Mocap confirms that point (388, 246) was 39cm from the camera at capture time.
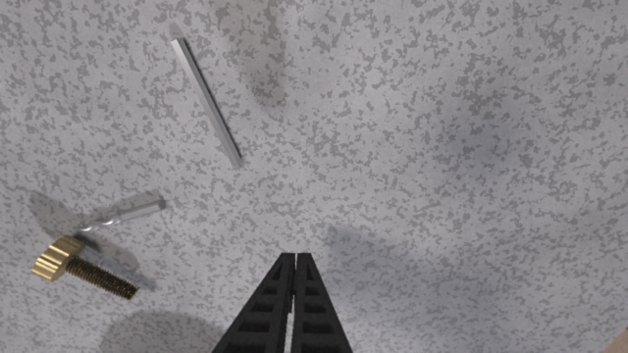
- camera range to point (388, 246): 39cm.
